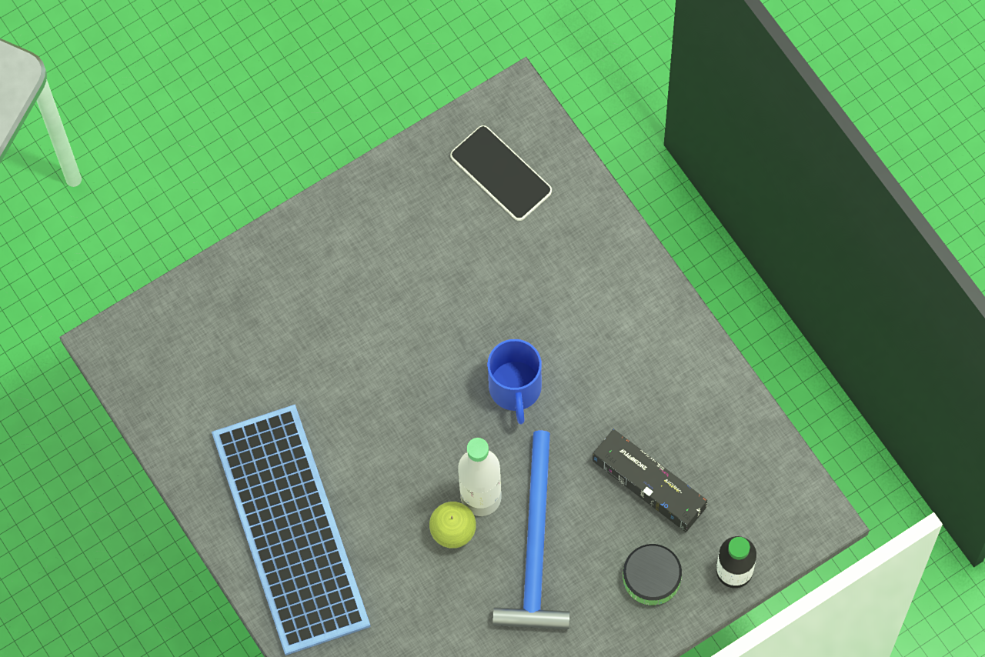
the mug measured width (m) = 0.08
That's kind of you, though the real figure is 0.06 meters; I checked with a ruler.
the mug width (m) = 0.06
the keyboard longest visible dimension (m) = 0.28
